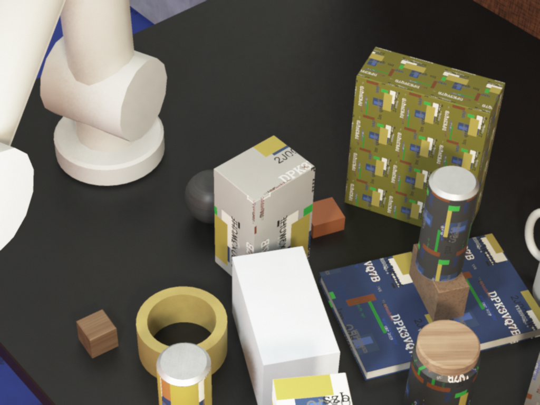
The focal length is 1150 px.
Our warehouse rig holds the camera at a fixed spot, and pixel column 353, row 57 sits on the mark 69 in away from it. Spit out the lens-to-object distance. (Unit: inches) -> 69 in
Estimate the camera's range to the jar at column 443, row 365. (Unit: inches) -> 45.6 in
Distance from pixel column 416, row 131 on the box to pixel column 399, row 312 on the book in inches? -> 8.7 in
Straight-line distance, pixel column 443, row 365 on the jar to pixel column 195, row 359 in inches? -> 9.9 in
